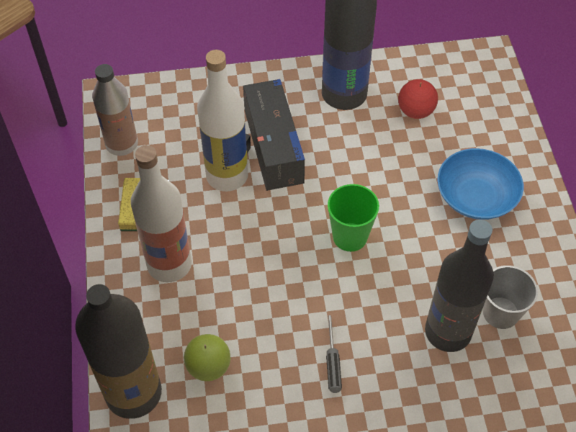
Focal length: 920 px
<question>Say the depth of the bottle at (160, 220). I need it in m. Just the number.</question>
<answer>1.37</answer>
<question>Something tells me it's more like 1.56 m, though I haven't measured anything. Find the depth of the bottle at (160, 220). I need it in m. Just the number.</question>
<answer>1.37</answer>
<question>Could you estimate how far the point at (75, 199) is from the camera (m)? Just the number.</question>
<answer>2.58</answer>
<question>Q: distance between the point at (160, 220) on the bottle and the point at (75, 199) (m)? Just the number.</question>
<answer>1.28</answer>
